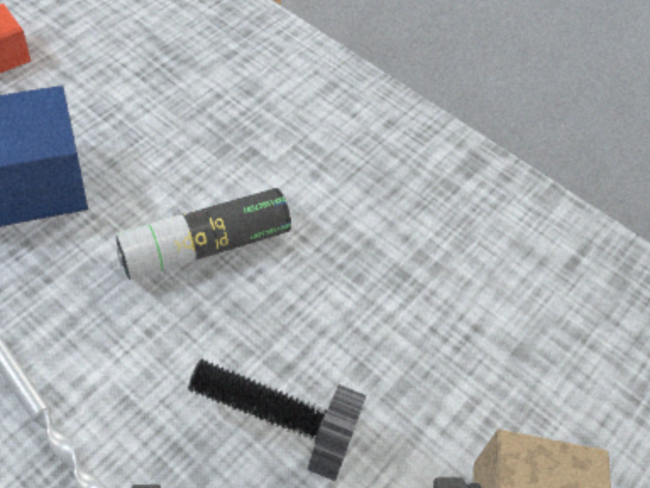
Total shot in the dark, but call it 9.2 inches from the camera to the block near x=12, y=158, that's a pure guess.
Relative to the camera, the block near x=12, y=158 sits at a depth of 11.4 inches.
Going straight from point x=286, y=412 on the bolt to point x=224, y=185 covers 4.4 inches.
